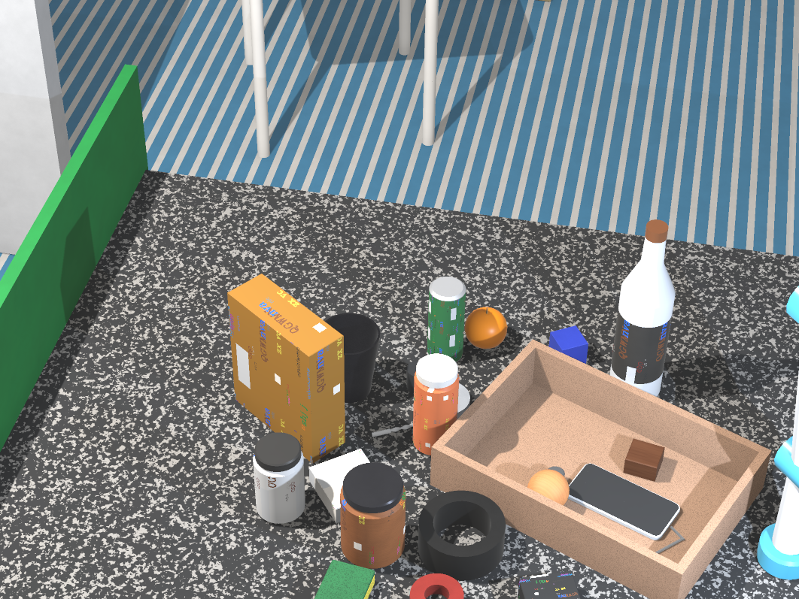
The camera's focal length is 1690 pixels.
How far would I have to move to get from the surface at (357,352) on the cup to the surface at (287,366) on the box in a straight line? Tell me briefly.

Around 0.13 meters, point to point.

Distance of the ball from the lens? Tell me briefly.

Depth: 2.25 meters.

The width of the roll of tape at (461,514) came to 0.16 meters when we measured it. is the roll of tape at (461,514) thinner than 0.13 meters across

nope

